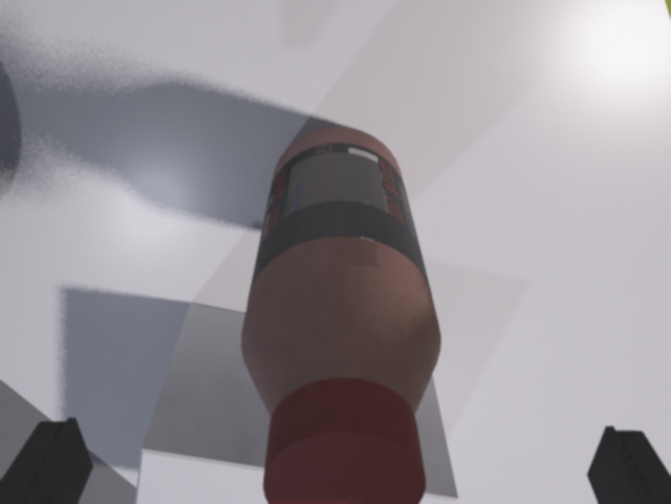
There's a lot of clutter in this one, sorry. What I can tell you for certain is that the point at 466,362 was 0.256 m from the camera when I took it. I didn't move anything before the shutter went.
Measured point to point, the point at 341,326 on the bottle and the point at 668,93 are 0.149 m apart.
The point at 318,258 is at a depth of 0.129 m.
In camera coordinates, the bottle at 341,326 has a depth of 0.117 m.
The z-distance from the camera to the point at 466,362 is 0.256 m.
